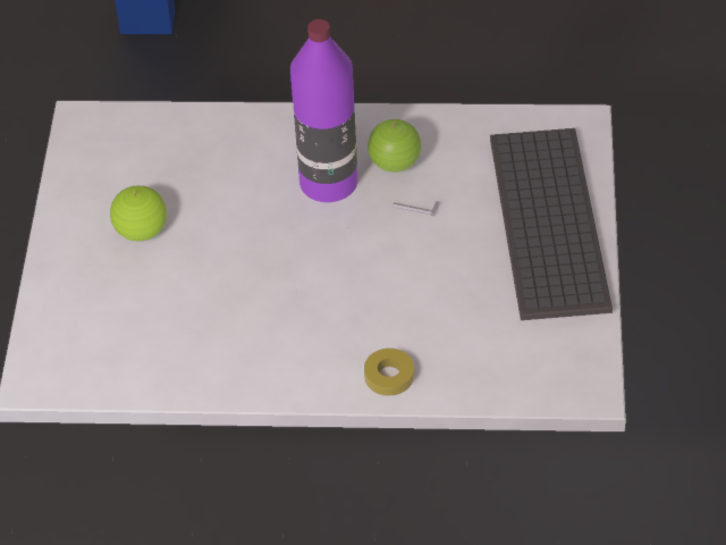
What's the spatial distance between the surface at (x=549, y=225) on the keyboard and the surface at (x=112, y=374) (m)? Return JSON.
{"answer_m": 0.67}
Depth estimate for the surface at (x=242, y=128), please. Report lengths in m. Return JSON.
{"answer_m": 3.21}
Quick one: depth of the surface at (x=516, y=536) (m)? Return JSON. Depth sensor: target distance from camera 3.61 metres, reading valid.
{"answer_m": 3.61}
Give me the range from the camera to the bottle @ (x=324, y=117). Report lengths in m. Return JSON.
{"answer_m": 2.97}
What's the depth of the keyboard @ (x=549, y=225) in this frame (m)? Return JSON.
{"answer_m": 3.04}
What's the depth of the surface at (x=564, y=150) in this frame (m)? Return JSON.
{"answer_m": 3.13}
